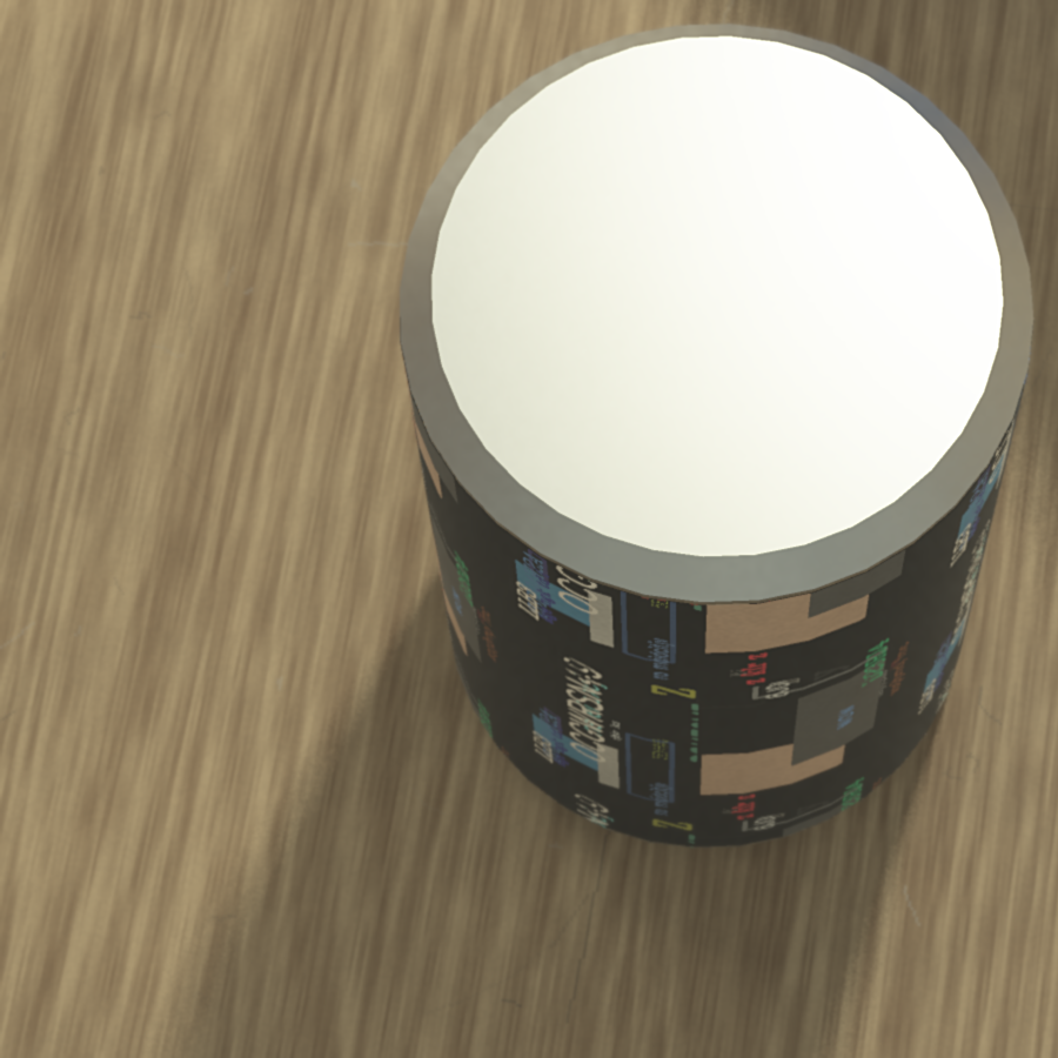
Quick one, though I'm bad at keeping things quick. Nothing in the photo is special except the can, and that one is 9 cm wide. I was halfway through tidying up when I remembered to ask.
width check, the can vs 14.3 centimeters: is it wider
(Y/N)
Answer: N
